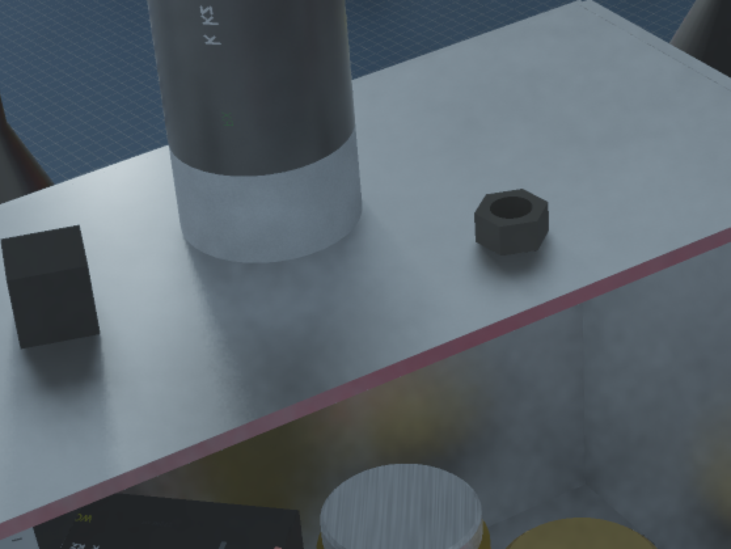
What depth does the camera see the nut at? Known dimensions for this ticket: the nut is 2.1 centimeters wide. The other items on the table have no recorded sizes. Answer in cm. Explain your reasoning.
True size = 2.1 cm, as given
Endpoints: (474, 222), (548, 222)
Apparent size = 548 - 474 = 74 px
Focal length ~ 2060 px
Depth = focal length * true size / apparent size = 2060 * 2.1 / 74 = 58.5 cm
